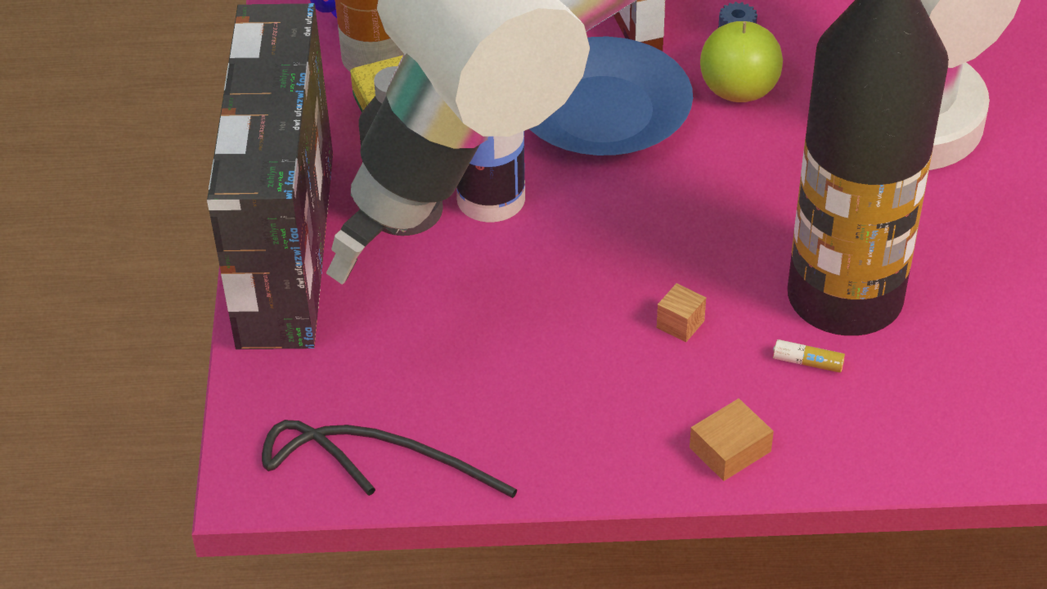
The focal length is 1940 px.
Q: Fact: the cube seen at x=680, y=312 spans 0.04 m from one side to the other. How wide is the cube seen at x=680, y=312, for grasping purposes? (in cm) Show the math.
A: True size = 4.0 cm (as stated)
Answer: 4.0 cm
